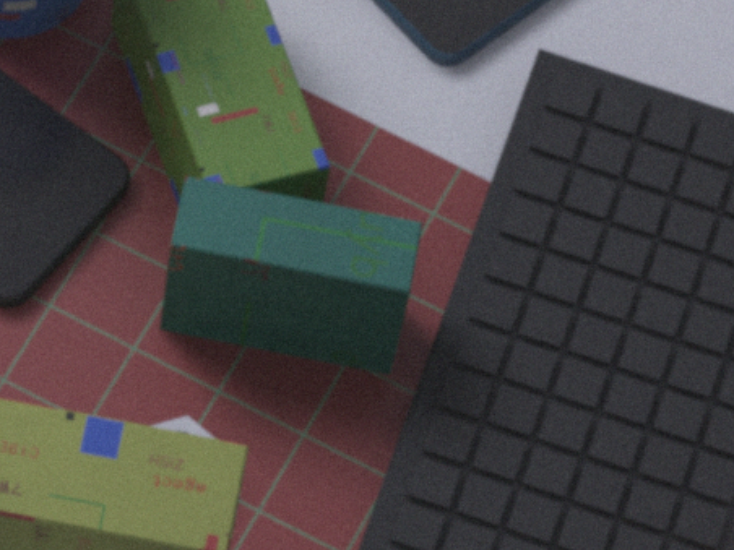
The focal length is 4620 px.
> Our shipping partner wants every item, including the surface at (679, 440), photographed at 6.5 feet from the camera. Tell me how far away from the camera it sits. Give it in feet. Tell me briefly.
5.5 feet.
